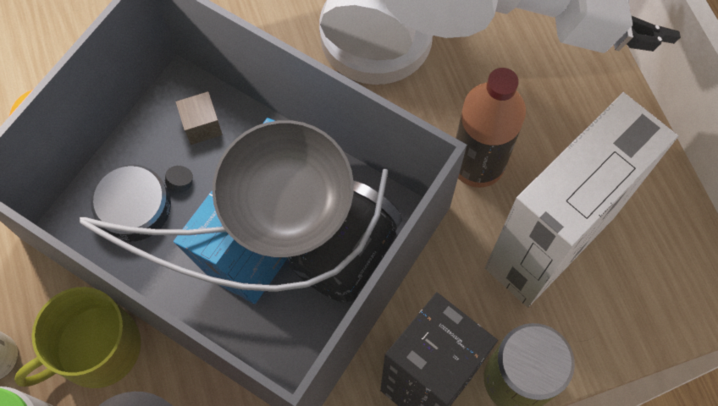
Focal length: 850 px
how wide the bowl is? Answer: 139 millimetres
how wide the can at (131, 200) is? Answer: 88 millimetres
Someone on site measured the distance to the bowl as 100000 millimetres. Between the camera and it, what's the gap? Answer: I think there's been a mix-up: it looks like 873 millimetres, not 100000 millimetres.
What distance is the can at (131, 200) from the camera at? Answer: 957 millimetres
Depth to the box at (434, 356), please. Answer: 731 millimetres
